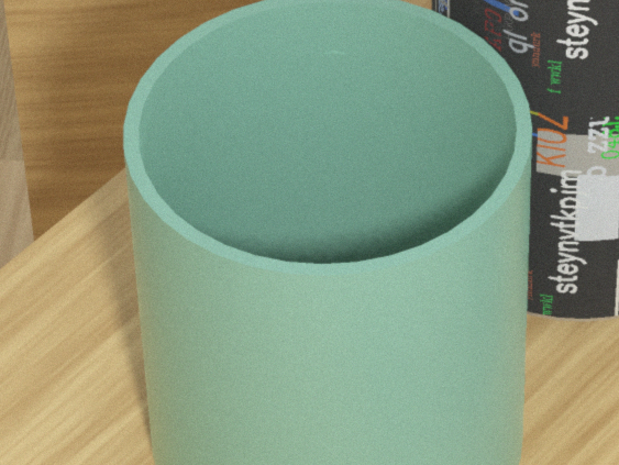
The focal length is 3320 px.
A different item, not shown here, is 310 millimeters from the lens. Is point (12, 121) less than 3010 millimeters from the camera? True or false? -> True
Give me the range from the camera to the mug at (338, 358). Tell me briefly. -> Close to 641 millimeters.
